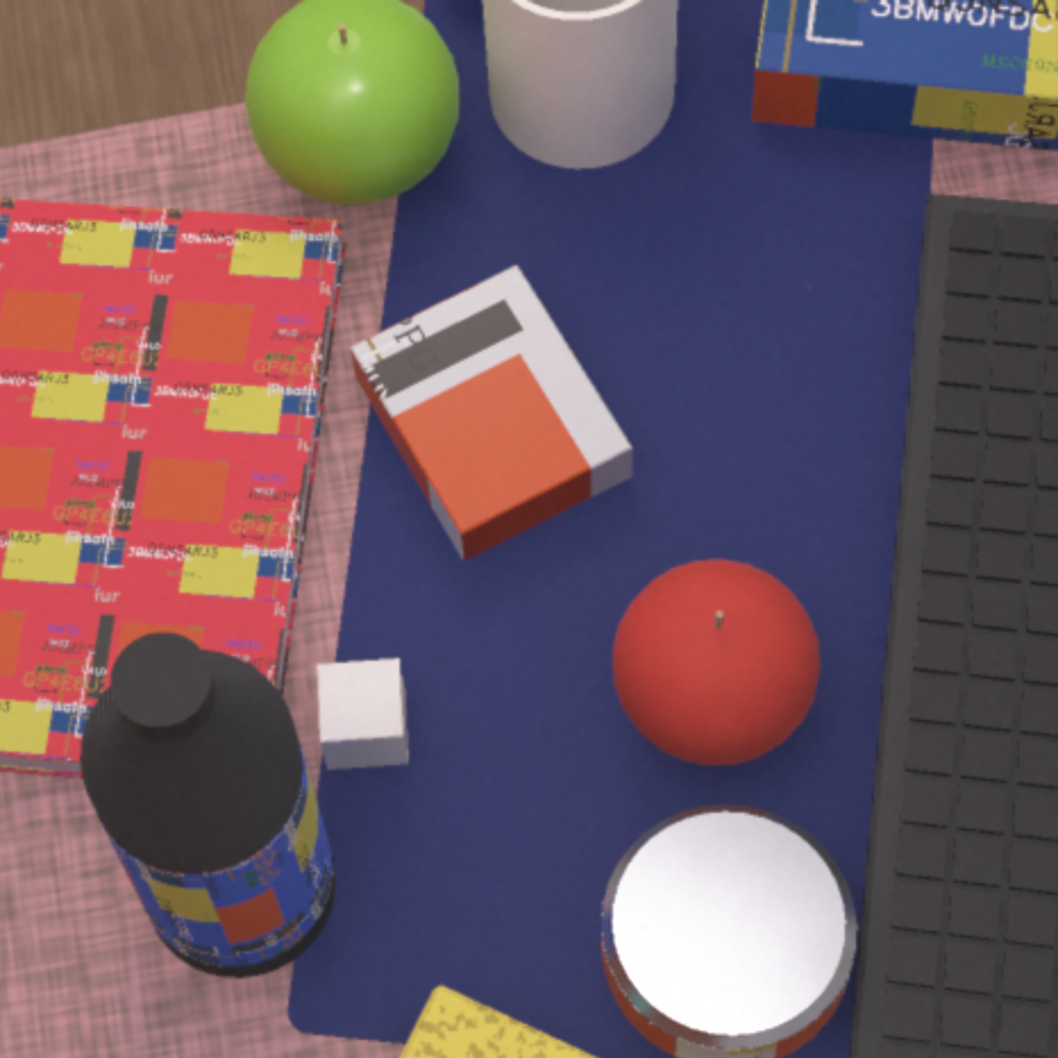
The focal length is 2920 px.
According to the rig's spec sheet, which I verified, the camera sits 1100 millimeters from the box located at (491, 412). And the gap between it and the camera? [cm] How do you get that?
Distance from the camera ≈ 110.0 cm, as given
There's nothing to calculate: the depth is 110.0 cm.
